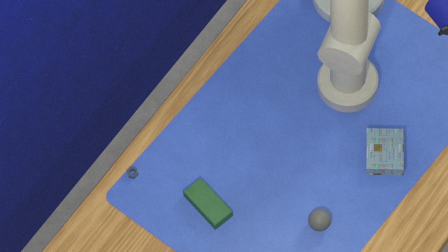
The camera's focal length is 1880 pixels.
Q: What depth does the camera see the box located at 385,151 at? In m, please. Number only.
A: 3.53
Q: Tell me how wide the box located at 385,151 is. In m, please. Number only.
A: 0.07
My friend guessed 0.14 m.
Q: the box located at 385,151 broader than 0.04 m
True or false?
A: true
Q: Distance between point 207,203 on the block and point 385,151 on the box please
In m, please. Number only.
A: 0.35
